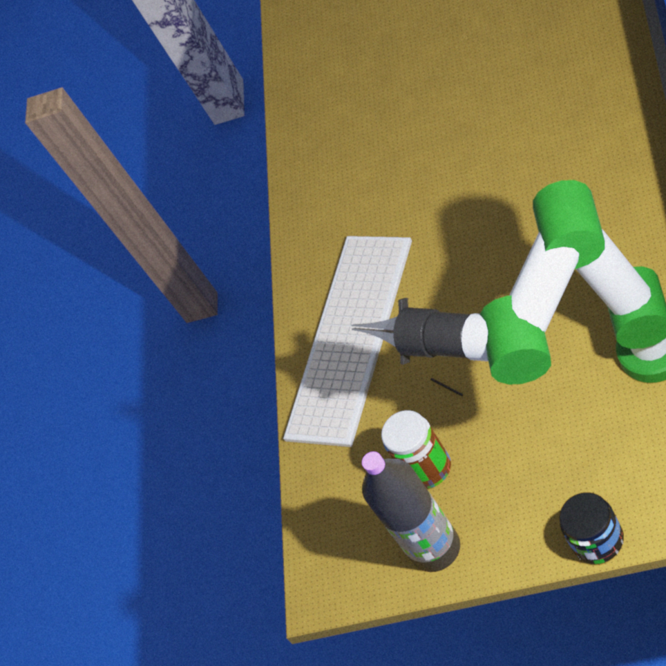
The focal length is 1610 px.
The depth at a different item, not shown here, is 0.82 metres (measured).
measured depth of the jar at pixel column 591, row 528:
2.46 metres
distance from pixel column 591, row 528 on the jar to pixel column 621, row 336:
0.31 metres
